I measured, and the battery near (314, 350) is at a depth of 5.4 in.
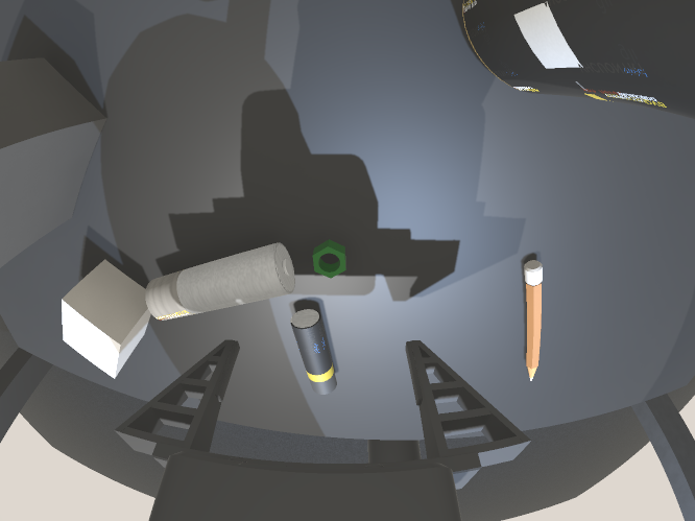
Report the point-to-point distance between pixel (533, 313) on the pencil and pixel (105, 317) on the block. 8.3 in.
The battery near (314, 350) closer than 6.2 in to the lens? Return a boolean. True
